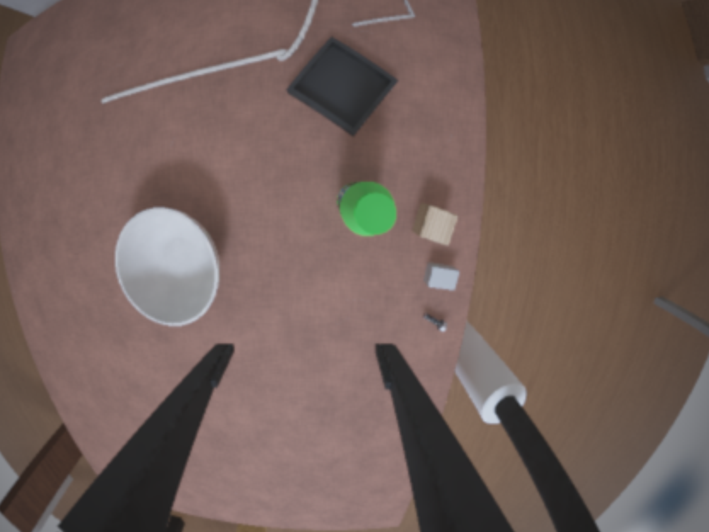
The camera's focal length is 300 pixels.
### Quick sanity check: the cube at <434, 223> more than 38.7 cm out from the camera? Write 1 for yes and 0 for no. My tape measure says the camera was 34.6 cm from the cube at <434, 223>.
0

